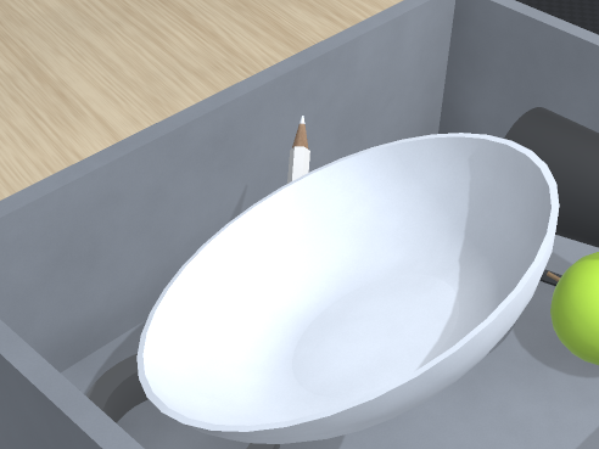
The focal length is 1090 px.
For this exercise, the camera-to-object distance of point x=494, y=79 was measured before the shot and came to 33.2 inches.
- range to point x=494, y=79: 33.2 inches
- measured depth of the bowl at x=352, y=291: 23.8 inches
